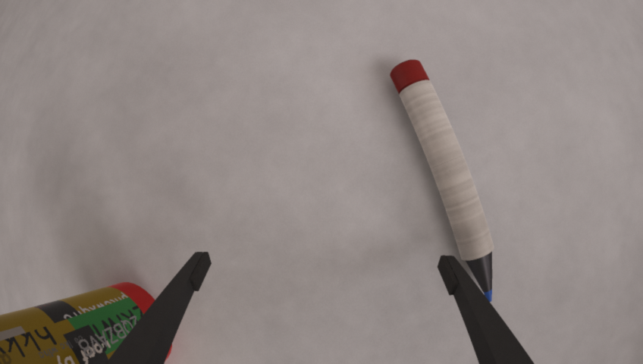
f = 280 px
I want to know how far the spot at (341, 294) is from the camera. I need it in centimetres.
approx. 12.3 cm

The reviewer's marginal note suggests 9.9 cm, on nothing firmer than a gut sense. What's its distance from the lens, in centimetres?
approx. 12.3 cm

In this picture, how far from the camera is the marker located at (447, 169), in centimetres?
approx. 10.8 cm

